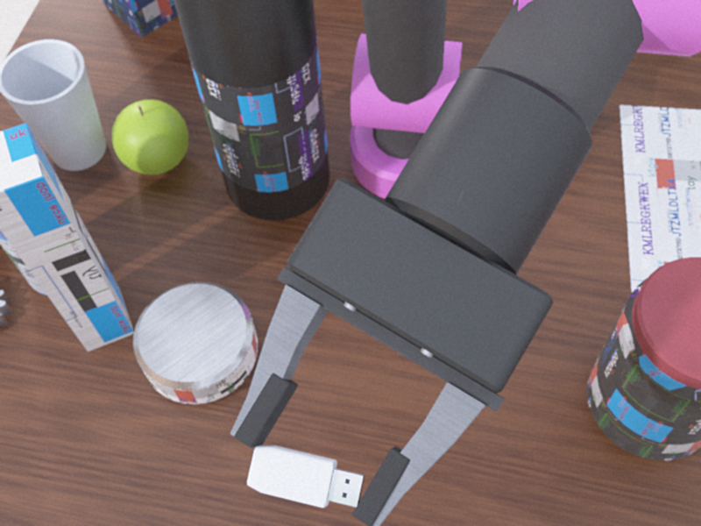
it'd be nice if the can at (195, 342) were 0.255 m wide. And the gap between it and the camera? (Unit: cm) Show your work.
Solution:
Actual span ≈ 8.3 cm
Opposite edges: (140, 365), (251, 320)
Span in the image = √((251 - 140)² + (365 - 320)²) = 120 px
Focal length ≈ 840 px
Distance = focal length × actual span / span in the image = 840 × 8.3 / 120 = 58.1 cm
